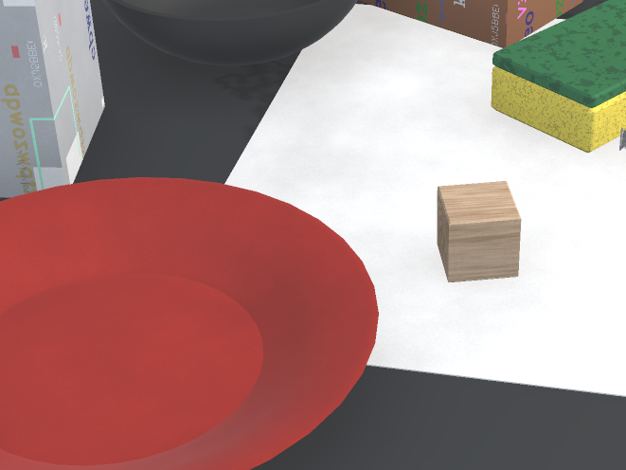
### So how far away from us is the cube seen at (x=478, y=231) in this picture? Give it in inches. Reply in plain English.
Looks like 19.9 in.

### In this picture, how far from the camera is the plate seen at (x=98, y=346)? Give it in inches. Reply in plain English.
About 19.3 in.

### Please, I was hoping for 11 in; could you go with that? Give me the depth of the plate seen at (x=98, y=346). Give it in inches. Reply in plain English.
Approximately 19.3 in.

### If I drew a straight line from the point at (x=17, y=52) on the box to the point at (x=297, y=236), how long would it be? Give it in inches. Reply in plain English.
Around 5.2 in, point to point.

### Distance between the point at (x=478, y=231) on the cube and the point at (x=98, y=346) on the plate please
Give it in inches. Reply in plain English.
Estimated: 5.6 in.

